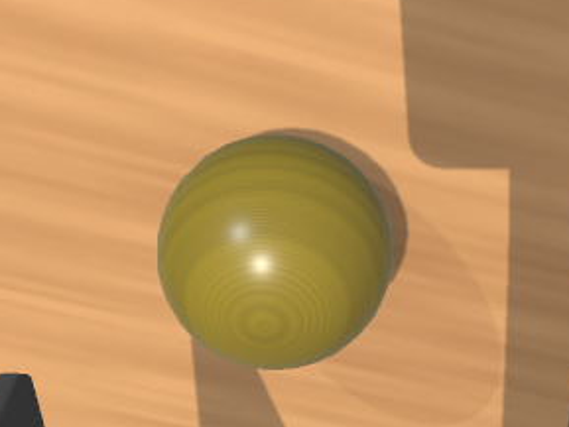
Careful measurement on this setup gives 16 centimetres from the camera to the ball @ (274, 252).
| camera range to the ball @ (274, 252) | 16 centimetres. |
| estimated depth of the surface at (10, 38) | 19 centimetres. |
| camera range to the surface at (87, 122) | 20 centimetres. |
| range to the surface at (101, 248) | 22 centimetres. |
